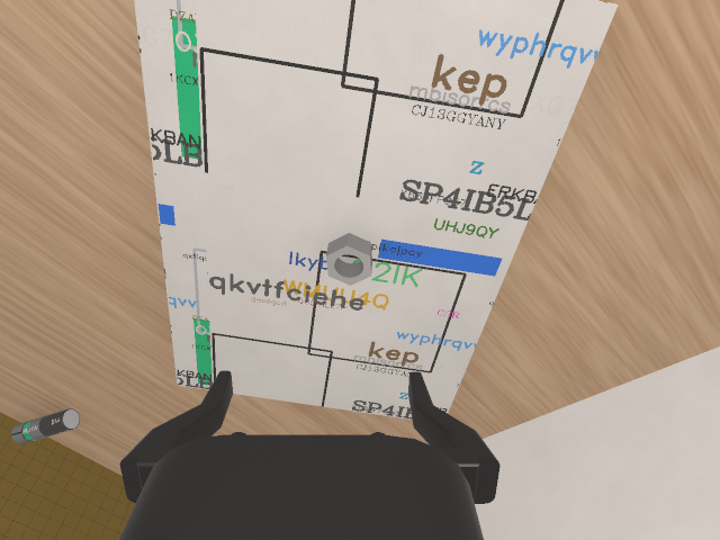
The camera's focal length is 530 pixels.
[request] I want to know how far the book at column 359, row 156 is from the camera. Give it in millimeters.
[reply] Somewhere near 212 mm.
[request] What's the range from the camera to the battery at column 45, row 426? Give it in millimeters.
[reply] It's about 364 mm away.
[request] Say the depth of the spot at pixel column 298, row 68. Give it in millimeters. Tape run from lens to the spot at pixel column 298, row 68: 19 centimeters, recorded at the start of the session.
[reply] 190 mm, going by the figure you gave.
